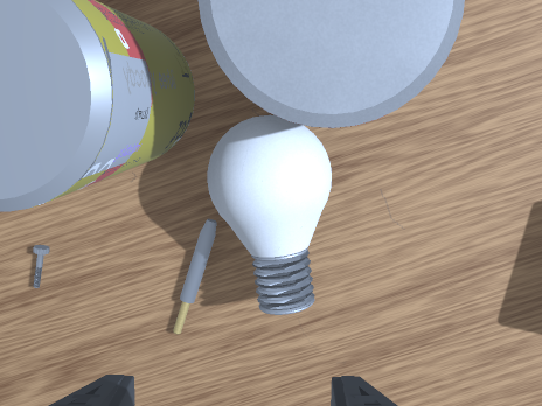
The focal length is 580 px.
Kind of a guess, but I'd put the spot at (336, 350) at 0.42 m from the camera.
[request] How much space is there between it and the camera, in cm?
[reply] 29
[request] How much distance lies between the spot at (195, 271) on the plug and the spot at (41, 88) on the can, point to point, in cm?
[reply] 14.3
